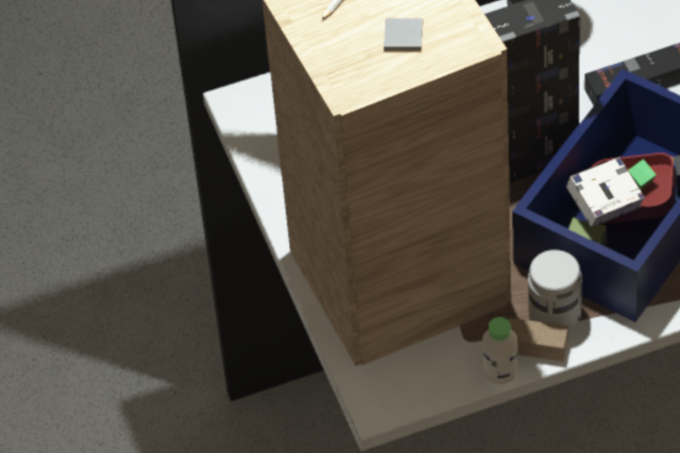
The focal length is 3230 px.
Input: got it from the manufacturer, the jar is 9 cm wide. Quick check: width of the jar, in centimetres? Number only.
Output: 9
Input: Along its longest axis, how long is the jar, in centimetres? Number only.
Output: 13
